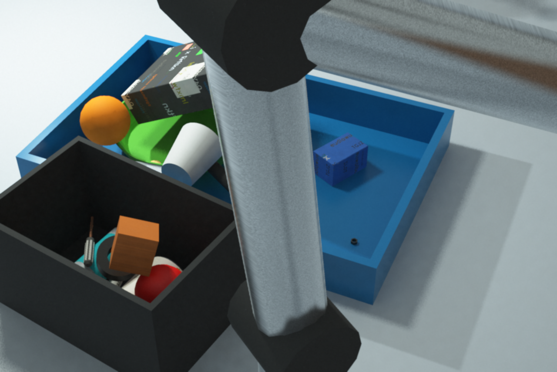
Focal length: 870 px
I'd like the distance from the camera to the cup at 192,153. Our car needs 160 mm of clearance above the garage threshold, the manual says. 1330 mm
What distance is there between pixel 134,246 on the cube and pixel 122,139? 451 mm
